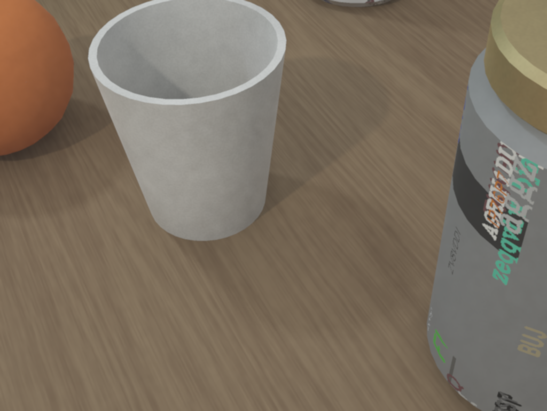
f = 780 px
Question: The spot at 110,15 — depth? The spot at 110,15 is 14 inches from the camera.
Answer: 14 inches.

